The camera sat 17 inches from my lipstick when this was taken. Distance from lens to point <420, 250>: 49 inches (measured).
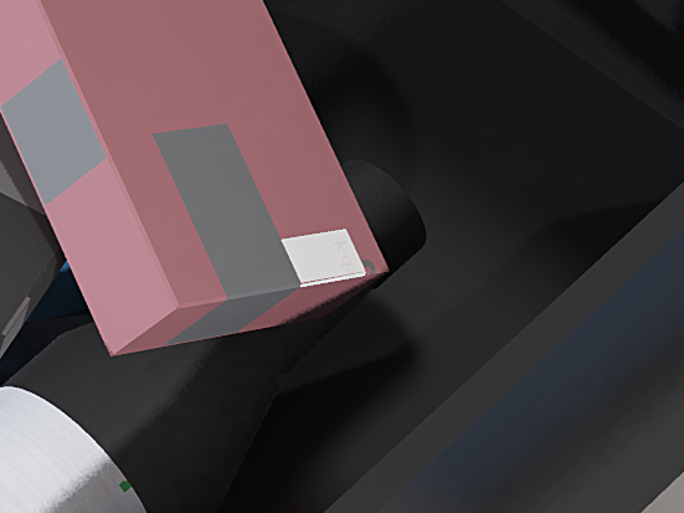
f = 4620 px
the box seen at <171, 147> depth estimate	44 inches
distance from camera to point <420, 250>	49 inches
